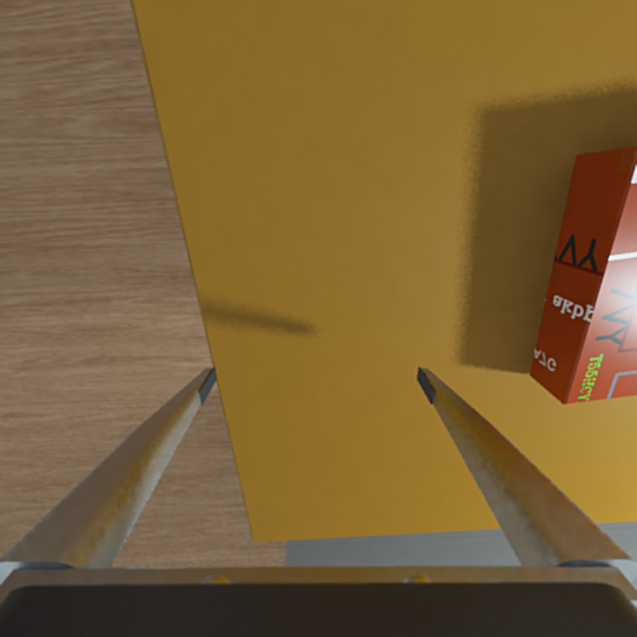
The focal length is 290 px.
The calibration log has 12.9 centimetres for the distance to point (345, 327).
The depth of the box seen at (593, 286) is 10.3 centimetres.
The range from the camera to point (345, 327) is 12.9 centimetres.
